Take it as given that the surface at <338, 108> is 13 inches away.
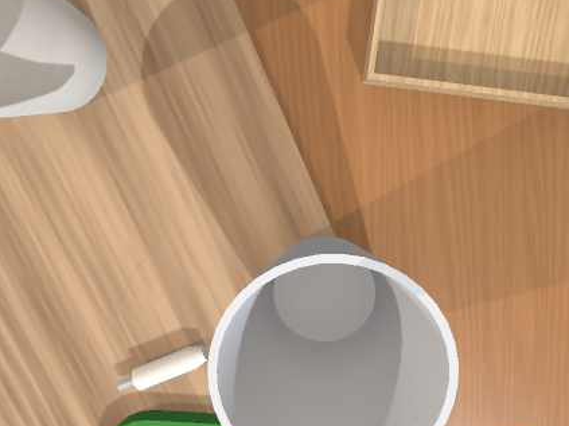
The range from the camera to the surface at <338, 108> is 13 inches.
